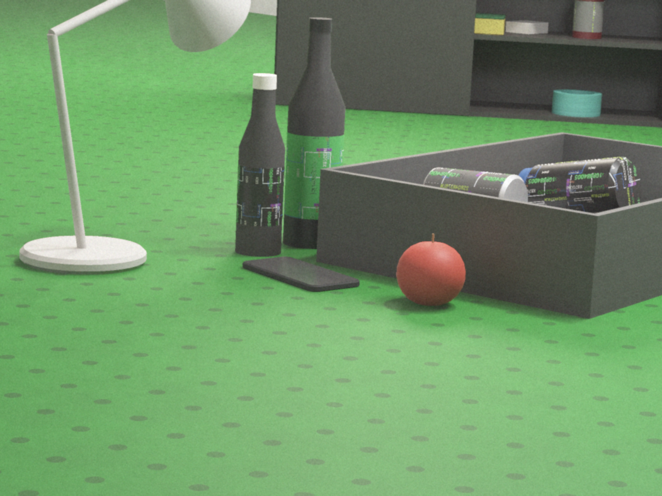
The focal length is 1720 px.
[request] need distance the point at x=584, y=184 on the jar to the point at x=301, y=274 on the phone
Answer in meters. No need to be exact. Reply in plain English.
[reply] From the point at x=584, y=184 on the jar to the point at x=301, y=274 on the phone it is 0.4 meters.
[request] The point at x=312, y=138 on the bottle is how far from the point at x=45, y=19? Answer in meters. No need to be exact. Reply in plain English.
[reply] A string stretched from the point at x=312, y=138 on the bottle to the point at x=45, y=19 would measure 3.8 meters.
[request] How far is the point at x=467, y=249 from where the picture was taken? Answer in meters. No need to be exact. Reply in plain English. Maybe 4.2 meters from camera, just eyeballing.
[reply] The distance between the lens and the point at x=467, y=249 is 2.1 meters.
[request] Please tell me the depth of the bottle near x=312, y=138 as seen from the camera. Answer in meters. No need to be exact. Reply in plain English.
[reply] Relative to the camera, the bottle near x=312, y=138 sits at a depth of 2.2 meters.
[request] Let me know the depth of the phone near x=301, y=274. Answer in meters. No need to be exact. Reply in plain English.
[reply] The camera is separated from the phone near x=301, y=274 by 2.1 meters.
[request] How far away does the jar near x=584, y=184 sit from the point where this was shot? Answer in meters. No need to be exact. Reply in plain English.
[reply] Along the camera's viewing axis, the jar near x=584, y=184 is 2.1 meters out.
